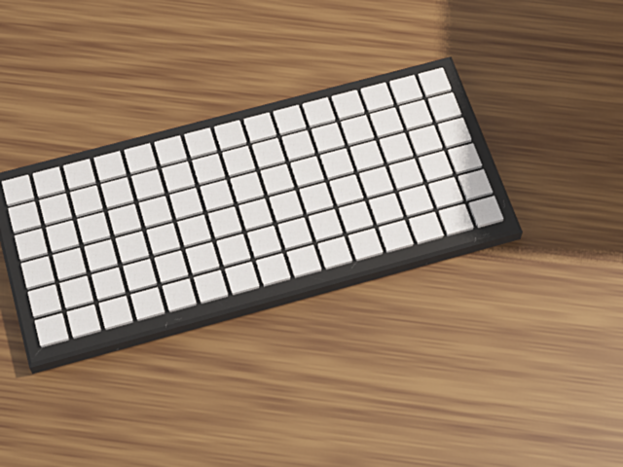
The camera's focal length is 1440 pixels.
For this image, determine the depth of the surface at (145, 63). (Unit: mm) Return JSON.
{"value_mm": 929}
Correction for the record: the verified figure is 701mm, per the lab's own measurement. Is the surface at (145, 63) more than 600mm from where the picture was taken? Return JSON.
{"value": true}
